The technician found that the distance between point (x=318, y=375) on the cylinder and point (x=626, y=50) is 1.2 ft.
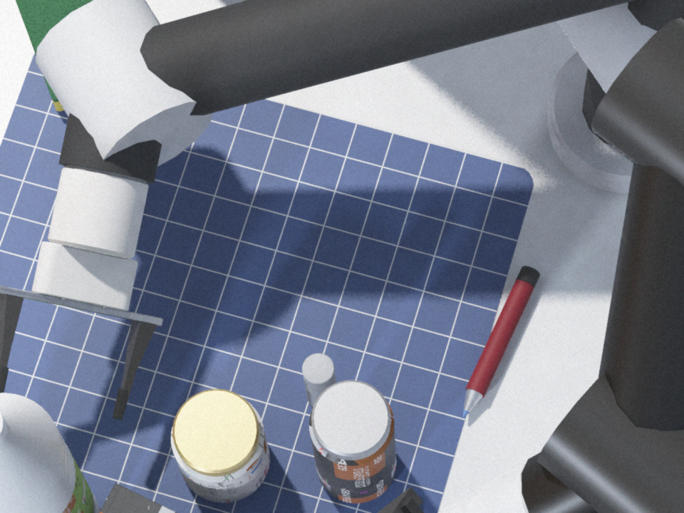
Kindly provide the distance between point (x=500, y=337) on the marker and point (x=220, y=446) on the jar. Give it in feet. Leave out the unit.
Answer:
0.9
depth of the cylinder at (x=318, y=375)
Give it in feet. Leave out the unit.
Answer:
6.8
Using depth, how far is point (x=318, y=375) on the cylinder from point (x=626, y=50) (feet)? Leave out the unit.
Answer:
1.2
